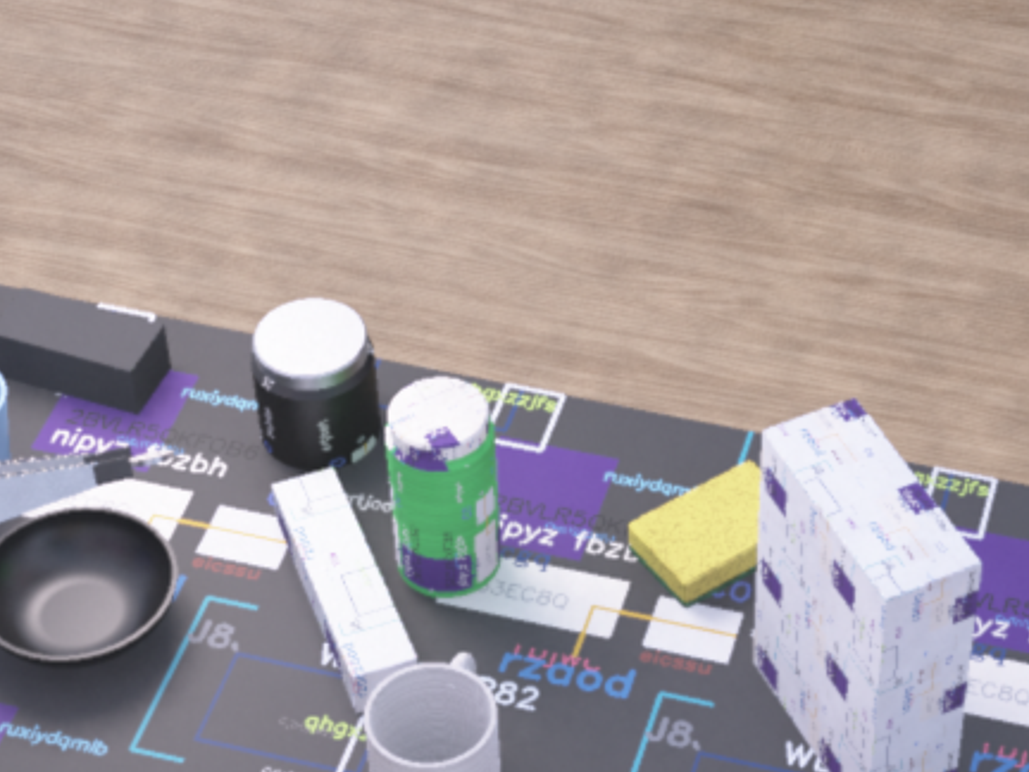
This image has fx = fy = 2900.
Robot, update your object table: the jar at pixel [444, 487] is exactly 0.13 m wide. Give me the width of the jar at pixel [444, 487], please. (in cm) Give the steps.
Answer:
True span = 13.0 cm (from the question)
There's nothing to calculate: the width is 13.0 cm.
